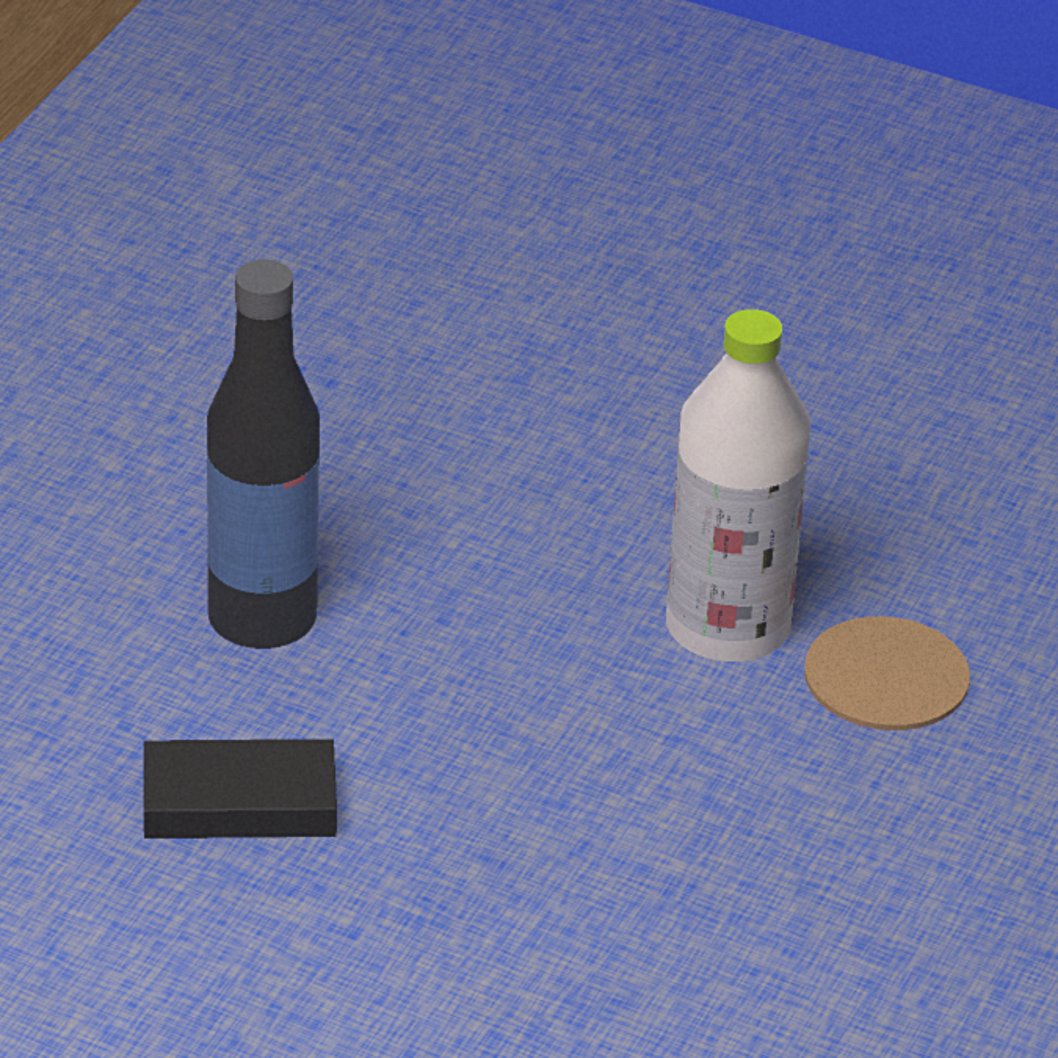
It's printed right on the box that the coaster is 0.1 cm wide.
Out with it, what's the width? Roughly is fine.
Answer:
Roughly 0.1 m. The 0.1 cm figure must have the wrong number or unit.
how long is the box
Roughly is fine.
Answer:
0.1 m
